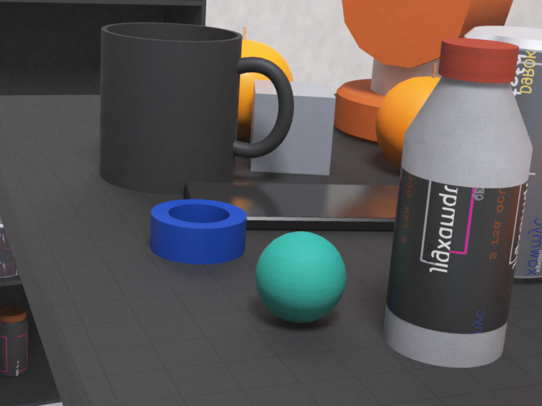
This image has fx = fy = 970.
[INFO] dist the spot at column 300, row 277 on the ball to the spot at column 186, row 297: 0.067 meters
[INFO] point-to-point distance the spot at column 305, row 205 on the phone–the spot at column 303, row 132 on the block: 0.103 meters
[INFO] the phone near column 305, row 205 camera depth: 0.567 meters
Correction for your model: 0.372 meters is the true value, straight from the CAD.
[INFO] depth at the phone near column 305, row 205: 0.372 meters
